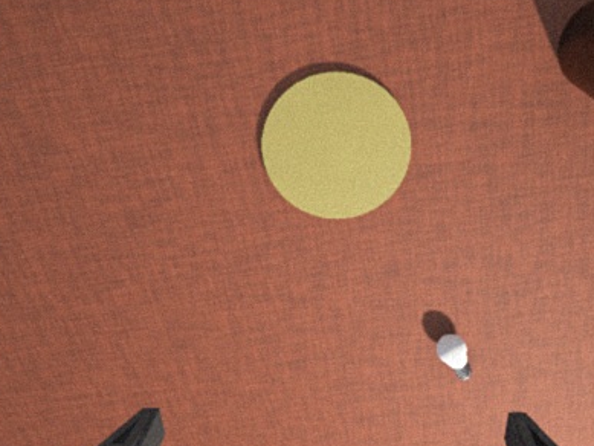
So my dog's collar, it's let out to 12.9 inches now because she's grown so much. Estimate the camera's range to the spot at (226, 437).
16.2 inches

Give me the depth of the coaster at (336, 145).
12.4 inches

